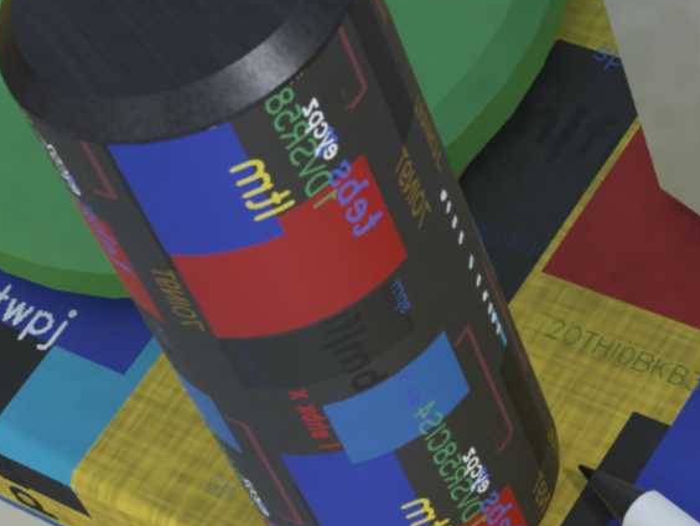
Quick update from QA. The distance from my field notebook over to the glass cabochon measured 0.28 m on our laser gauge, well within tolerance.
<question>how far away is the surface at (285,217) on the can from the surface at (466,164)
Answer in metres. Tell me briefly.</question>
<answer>It's about 0.138 m.</answer>
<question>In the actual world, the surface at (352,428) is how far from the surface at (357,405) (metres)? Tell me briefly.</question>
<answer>It comes to 0.006 m.</answer>
